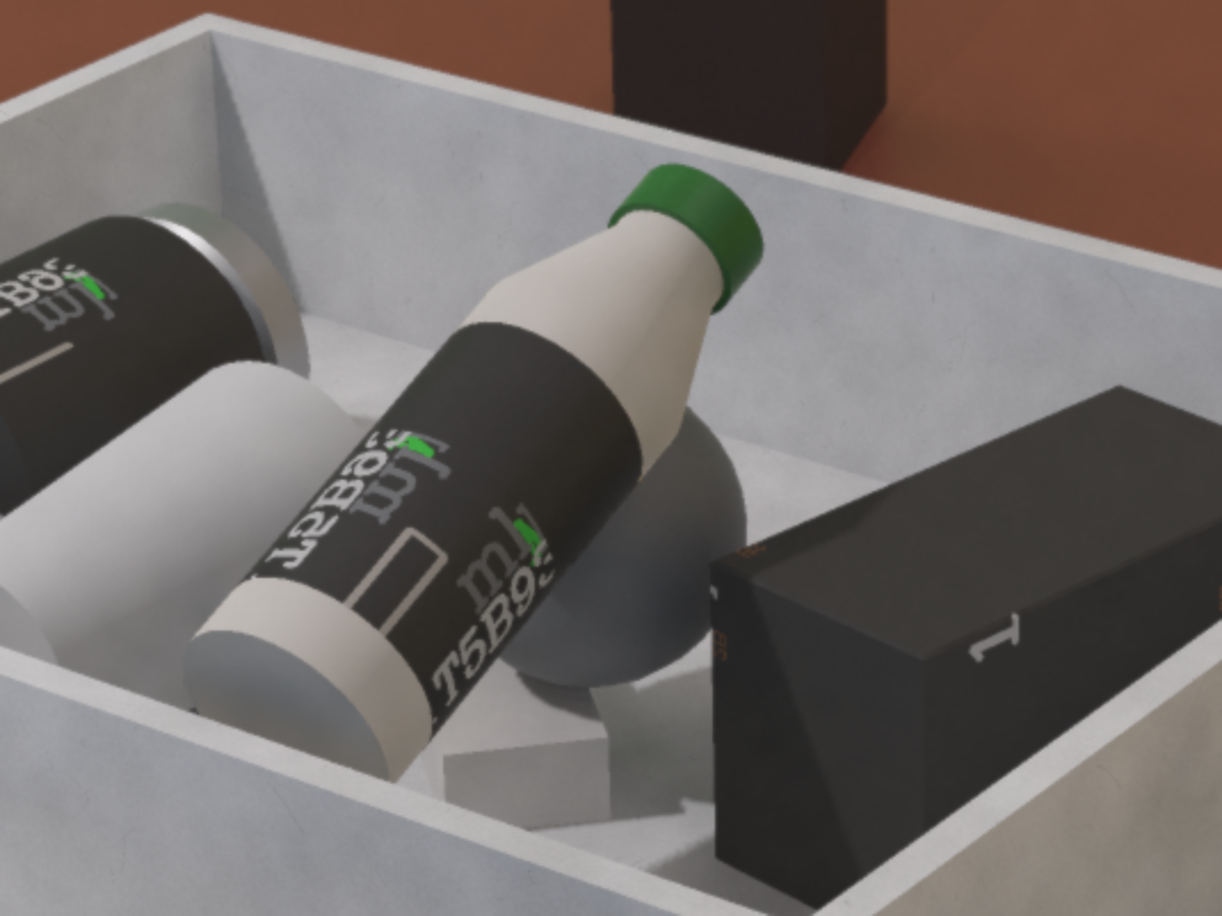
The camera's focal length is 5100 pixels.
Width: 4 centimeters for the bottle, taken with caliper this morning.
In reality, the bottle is 4 centimeters wide.
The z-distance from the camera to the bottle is 84 centimeters.
